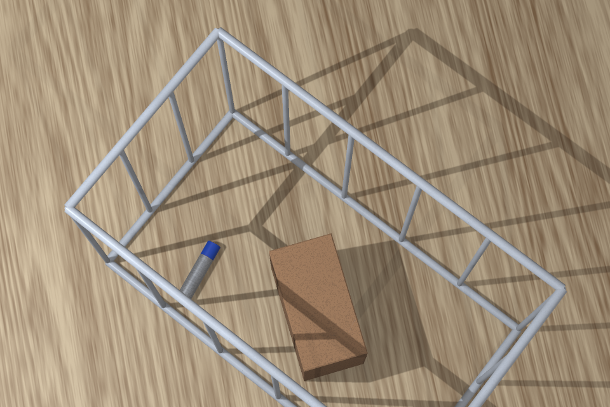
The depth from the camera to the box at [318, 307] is 88.1 centimeters.
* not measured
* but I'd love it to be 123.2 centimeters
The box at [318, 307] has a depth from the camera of 88.1 centimeters.
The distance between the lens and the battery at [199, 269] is 94.1 centimeters.
